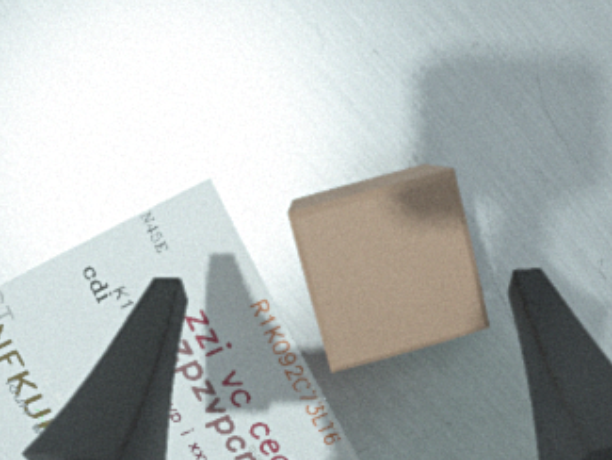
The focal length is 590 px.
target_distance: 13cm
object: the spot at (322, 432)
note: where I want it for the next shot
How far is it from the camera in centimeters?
Roughly 16.1cm.
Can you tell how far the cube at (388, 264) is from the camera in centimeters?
Roughly 11.9cm.
